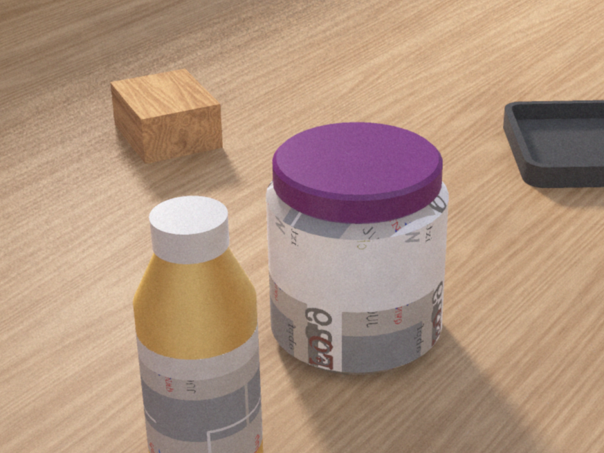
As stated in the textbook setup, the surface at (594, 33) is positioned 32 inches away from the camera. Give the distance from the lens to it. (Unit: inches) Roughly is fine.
32 inches
